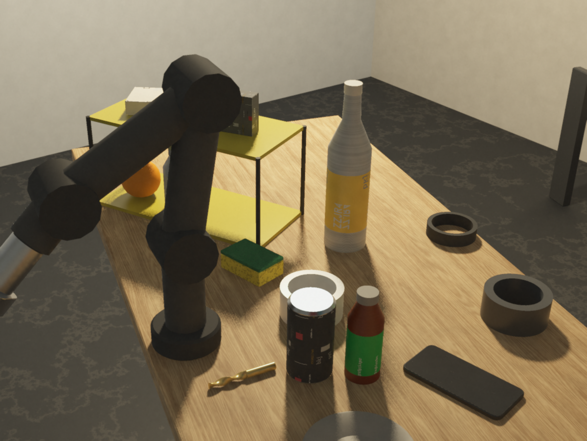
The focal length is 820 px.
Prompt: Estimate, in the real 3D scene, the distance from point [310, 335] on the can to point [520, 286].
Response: Around 0.402 m

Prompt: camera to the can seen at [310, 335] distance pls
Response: Around 1.1 m

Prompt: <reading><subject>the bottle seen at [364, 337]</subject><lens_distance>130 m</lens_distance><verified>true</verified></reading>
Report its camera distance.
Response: That 130 m doesn't fit this picture. I'd estimate 1.108 m.

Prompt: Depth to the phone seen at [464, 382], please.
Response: Around 1.142 m

